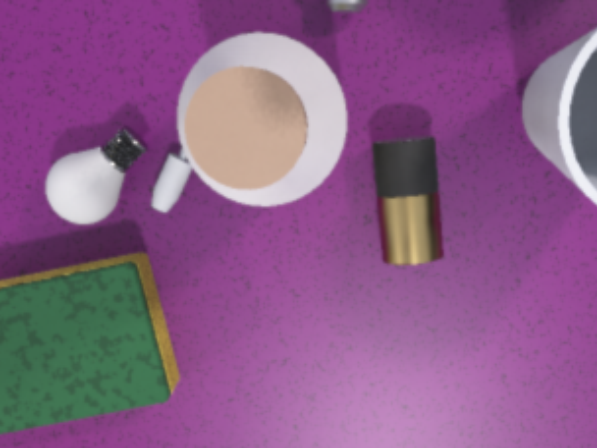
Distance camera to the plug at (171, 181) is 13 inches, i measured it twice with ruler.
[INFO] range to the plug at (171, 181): 13 inches
